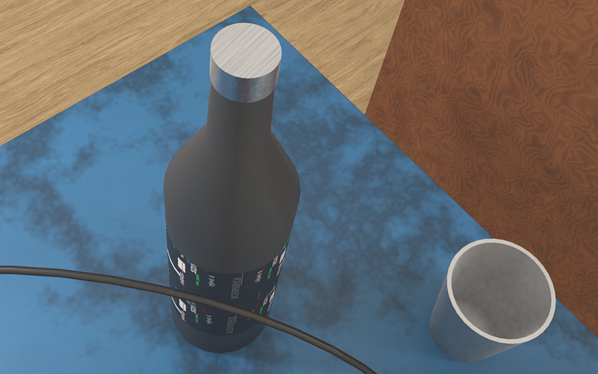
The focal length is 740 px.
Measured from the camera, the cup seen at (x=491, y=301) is 0.582 m away.
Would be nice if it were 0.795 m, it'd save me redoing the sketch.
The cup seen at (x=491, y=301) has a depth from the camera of 0.582 m.
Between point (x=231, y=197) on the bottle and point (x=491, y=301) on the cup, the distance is 0.293 m.
